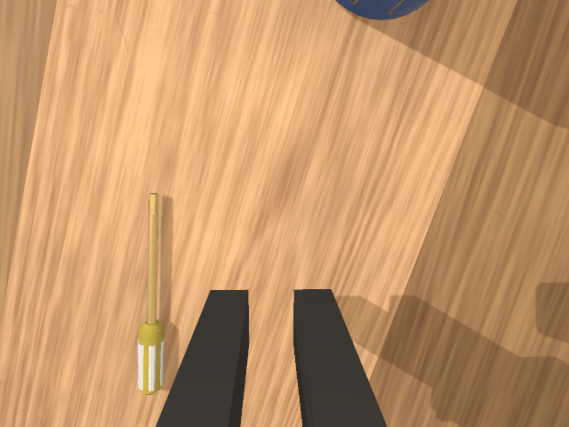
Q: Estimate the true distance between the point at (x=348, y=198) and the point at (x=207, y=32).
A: 0.107 metres
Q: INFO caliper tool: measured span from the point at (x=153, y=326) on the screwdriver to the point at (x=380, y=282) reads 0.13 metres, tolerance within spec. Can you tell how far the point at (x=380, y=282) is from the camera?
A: 0.211 metres
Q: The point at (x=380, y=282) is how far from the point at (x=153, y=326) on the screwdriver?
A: 0.13 metres
